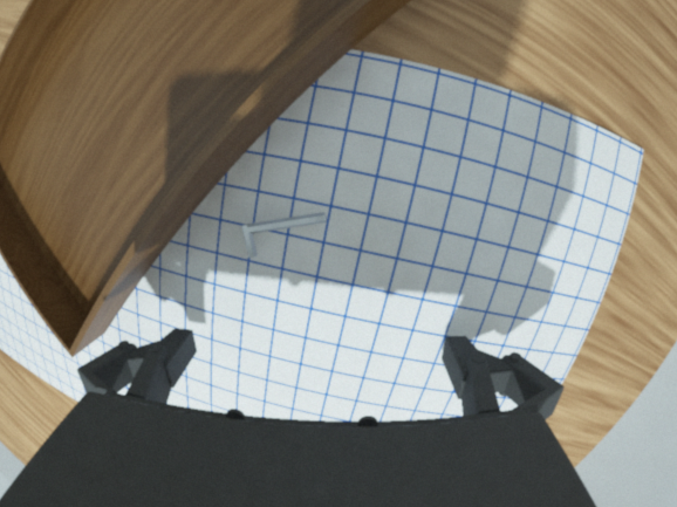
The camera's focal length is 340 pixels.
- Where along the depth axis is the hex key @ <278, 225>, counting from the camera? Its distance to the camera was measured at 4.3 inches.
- You said it's 4.3 inches.
